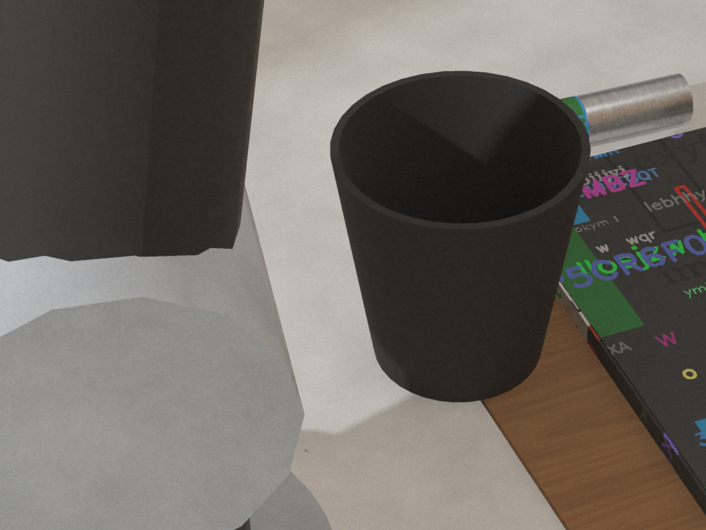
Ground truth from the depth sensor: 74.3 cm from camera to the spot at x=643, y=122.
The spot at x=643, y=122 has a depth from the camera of 74.3 cm.
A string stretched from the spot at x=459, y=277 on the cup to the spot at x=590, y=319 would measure 7.8 cm.
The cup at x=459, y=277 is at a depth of 60 cm.
